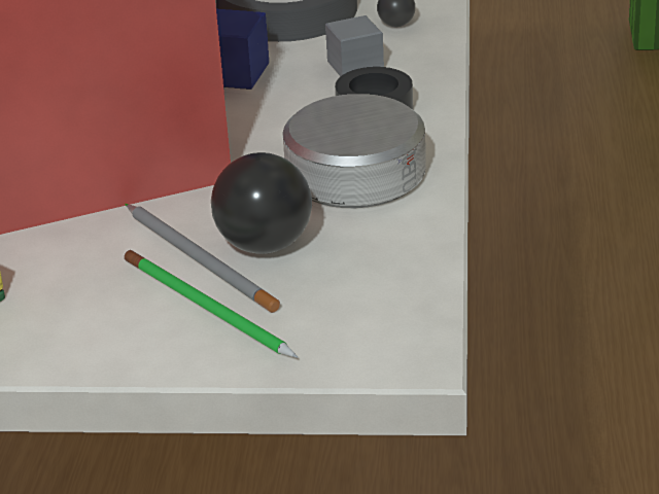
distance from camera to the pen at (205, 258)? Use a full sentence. The range from the camera to the pen at (205, 258) is 0.913 m.
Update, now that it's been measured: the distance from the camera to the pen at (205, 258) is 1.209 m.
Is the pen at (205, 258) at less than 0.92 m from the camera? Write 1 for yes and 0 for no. 0
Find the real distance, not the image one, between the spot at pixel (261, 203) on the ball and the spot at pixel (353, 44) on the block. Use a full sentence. The Euclidean distance from the spot at pixel (261, 203) on the ball to the spot at pixel (353, 44) on the block measures 0.309 m.
